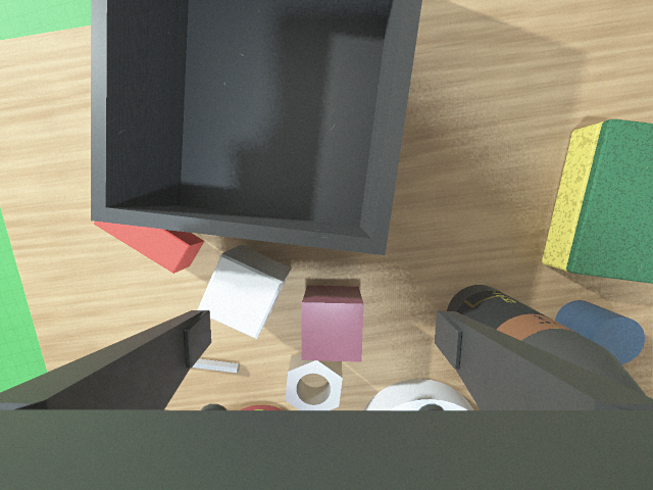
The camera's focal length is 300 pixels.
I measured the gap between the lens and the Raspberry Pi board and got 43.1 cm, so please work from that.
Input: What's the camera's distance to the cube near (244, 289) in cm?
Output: Depth: 18 centimeters.
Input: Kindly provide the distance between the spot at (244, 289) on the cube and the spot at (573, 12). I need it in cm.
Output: I get 27.2 centimeters.
